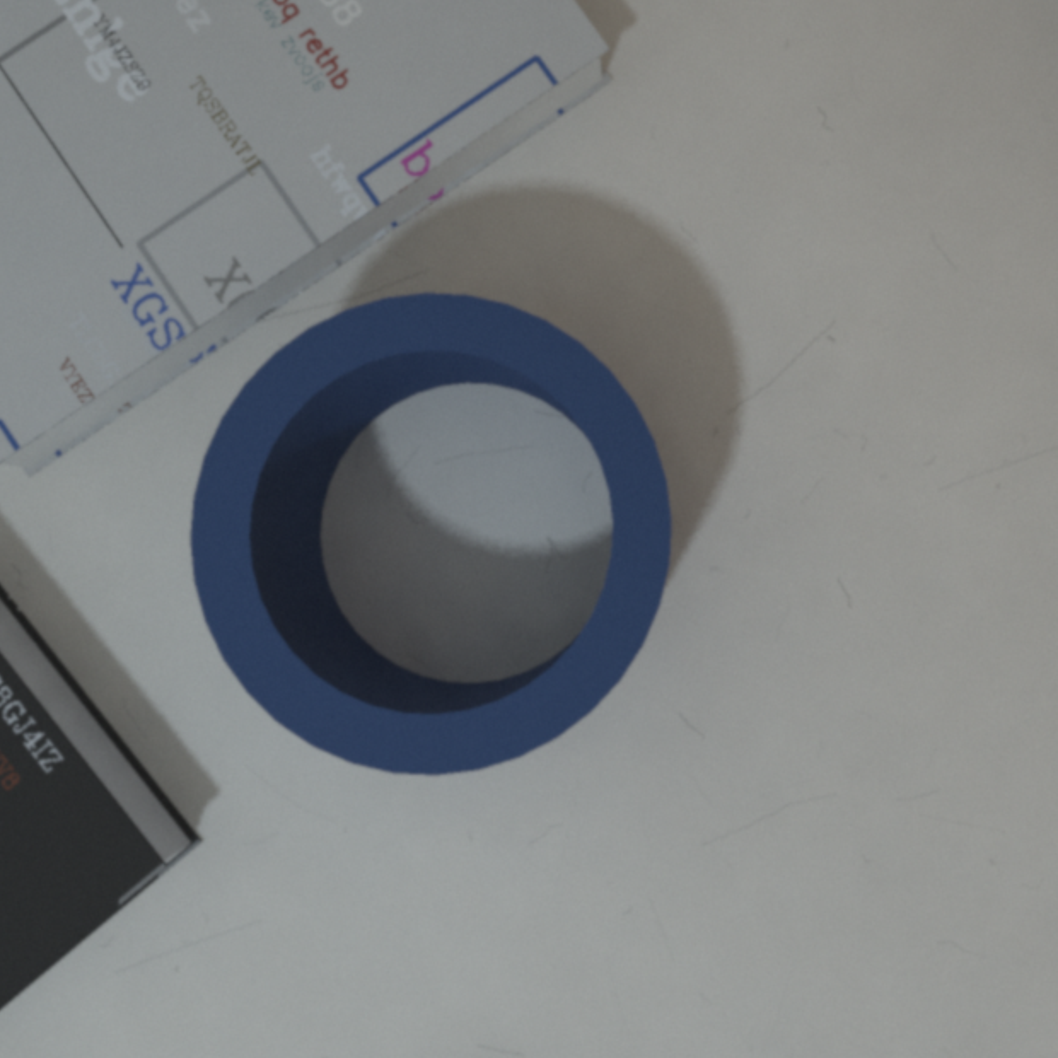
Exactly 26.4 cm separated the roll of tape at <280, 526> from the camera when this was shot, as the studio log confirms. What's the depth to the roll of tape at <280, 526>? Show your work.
Depth ≈ 26.4 cm (your figure)
There's nothing to calculate: the depth is 26.4 cm.
